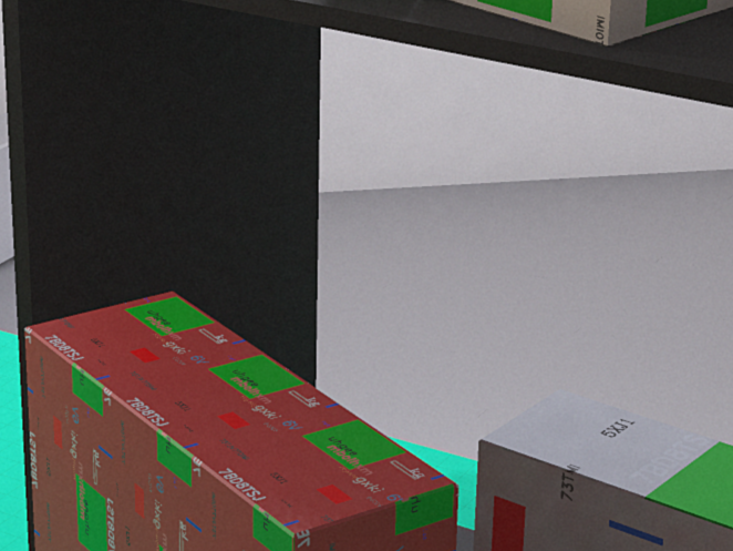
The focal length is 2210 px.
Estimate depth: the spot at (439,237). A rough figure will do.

I'd estimate 375 cm.

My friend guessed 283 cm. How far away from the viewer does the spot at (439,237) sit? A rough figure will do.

That's 375 cm.

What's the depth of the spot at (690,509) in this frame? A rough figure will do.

Around 86 cm.

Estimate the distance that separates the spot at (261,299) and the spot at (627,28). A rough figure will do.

Around 33 cm.

